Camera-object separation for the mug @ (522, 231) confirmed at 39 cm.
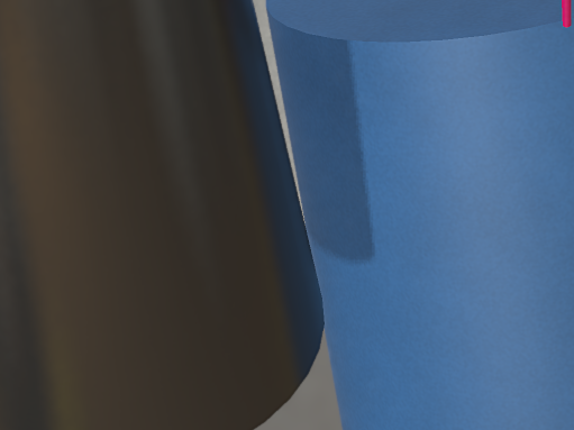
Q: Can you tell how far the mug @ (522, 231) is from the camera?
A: 39 cm
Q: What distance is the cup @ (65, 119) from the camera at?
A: 32.5 cm
